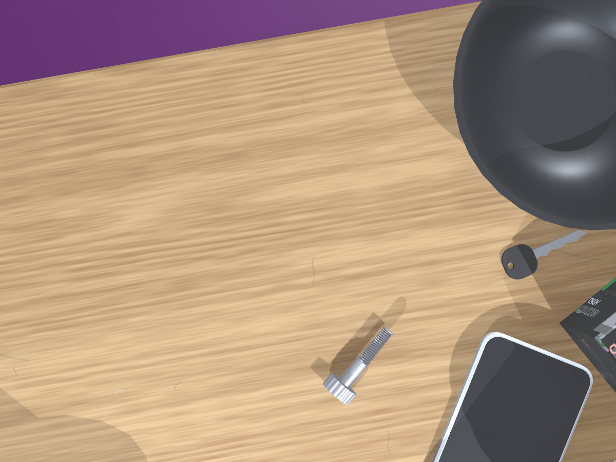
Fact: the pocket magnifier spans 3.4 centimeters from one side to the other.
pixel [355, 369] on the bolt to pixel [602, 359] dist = 13.6 centimeters
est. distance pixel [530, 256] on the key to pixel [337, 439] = 15.6 centimeters
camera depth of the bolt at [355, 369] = 50.8 centimeters
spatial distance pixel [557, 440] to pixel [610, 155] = 16.8 centimeters
